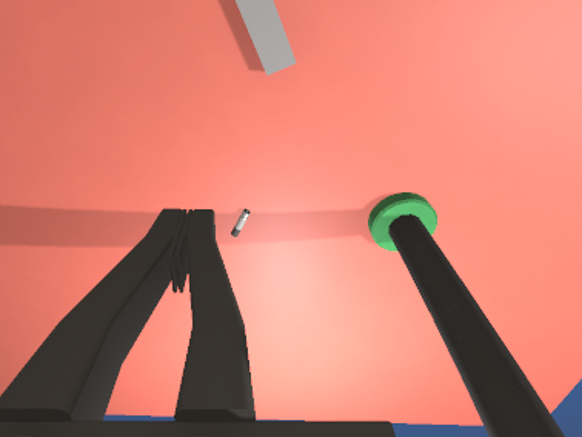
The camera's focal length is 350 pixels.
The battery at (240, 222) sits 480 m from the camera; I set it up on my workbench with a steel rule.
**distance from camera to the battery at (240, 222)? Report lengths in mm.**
480 m can't be right. It looks like about 484 mm.

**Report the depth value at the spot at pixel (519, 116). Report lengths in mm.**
442 mm

